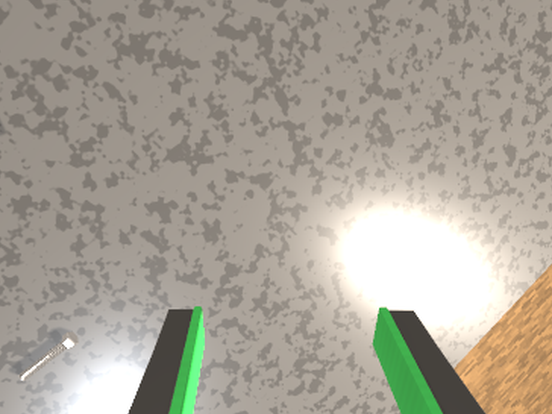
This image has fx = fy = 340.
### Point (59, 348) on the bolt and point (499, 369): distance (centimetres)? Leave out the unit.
190.7

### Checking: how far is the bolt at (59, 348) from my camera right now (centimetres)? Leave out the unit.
17.5

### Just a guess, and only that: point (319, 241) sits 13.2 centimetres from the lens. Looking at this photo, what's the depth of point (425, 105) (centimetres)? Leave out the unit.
22.7

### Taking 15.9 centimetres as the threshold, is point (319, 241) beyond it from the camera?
Yes.

